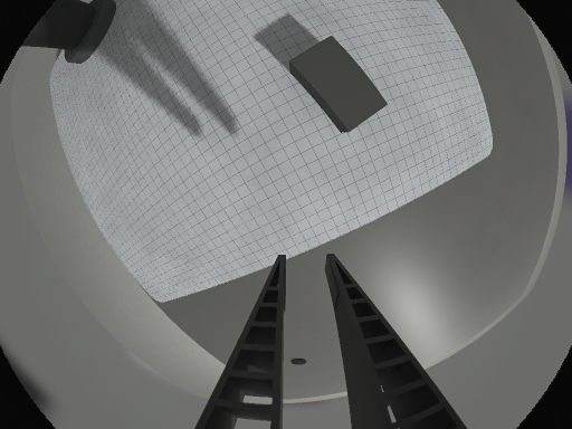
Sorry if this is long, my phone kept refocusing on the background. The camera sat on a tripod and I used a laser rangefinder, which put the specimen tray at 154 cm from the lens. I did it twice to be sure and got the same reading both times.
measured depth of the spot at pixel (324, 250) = 16 cm
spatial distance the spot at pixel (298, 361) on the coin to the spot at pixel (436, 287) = 23 cm
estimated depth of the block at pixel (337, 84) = 9 cm
